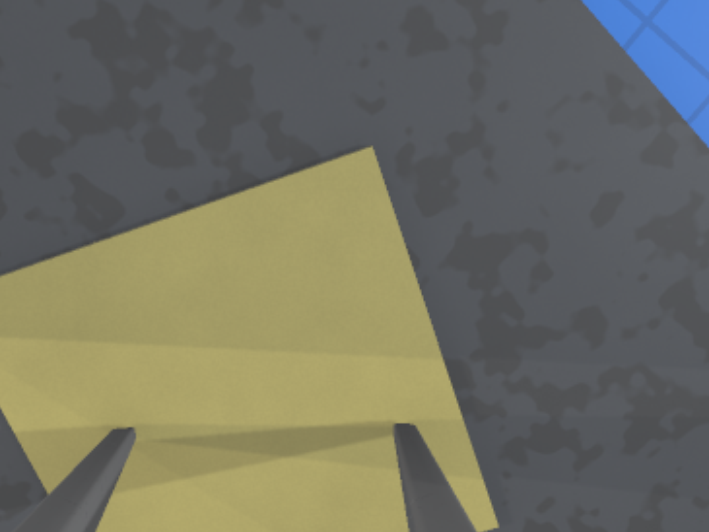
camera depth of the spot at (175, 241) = 5.8 in.
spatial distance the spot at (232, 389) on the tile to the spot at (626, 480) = 4.1 in.
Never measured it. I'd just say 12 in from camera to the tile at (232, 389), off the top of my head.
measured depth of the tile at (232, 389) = 6.3 in.
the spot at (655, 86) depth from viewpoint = 5.7 in.
